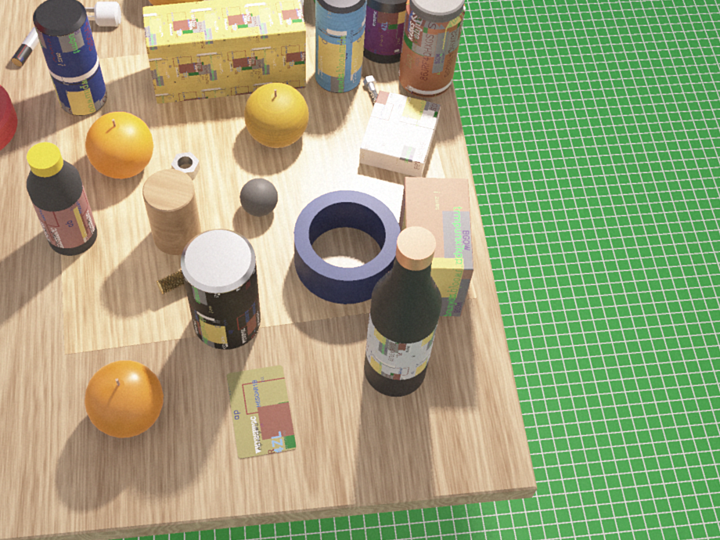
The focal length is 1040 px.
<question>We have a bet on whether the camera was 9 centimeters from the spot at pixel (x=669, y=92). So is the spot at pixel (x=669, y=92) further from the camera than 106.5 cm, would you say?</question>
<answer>Yes.</answer>
